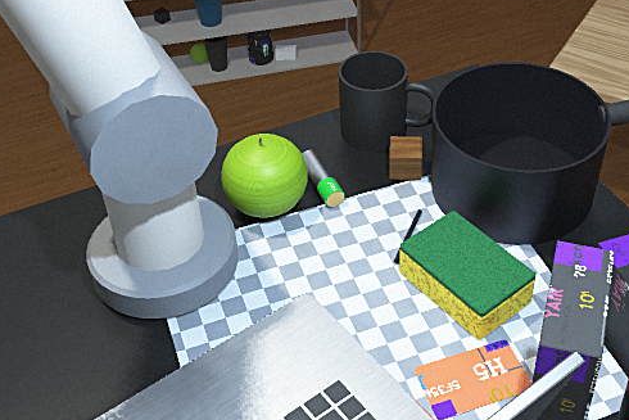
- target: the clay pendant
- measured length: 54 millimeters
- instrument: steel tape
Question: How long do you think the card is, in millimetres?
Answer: 84 millimeters

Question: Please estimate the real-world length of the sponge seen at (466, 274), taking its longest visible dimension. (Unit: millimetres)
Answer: 111 millimeters

